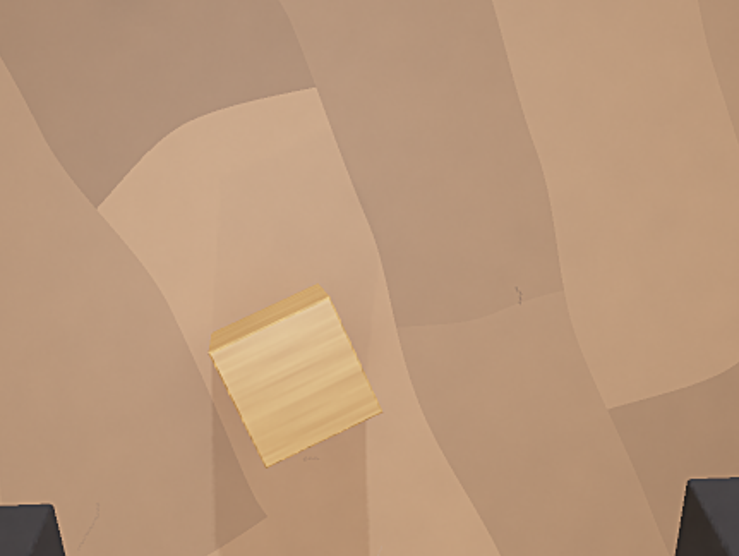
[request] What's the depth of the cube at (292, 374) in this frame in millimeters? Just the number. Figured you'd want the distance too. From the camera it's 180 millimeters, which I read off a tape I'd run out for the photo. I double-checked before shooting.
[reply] 180
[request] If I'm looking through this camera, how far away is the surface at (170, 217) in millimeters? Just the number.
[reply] 200
